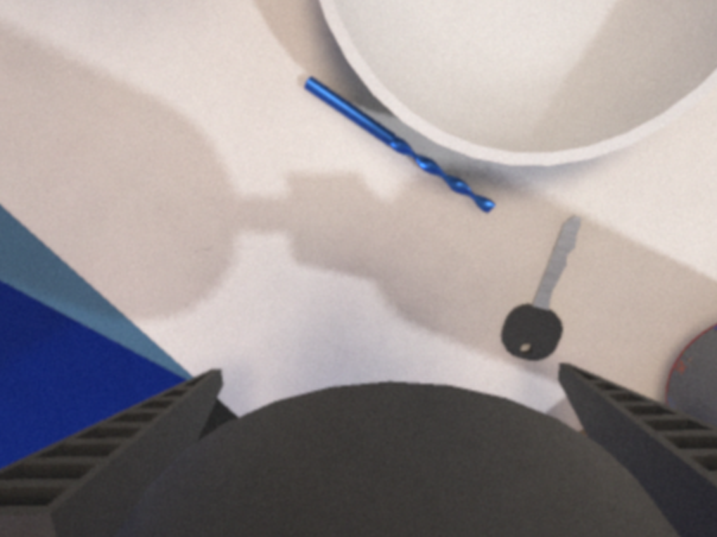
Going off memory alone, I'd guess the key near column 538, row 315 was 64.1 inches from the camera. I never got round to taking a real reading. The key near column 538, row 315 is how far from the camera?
Maybe 6.1 inches.
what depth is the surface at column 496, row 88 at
5.3 inches from the camera.
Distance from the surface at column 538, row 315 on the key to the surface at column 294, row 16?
About 4.7 inches, straight-line.
